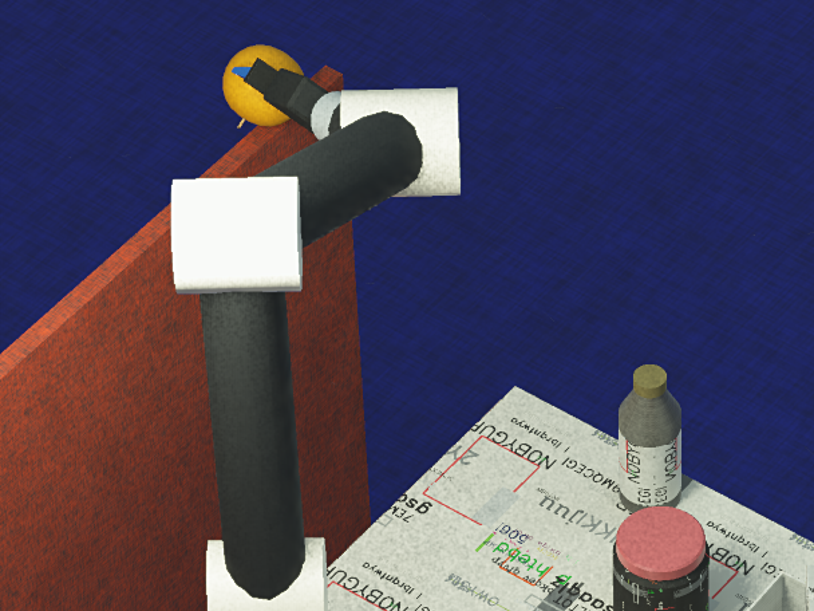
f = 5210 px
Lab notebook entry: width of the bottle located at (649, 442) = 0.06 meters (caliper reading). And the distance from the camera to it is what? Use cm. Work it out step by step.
True size ≈ 6.0 cm (as stated)
Edges: (619, 438), (680, 438)
Size in the image = 680 − 619 = 61 px
Depth = focal length × true size ÷ size in the image = 5210 × 6.0 ÷ 61 = 512.5 cm
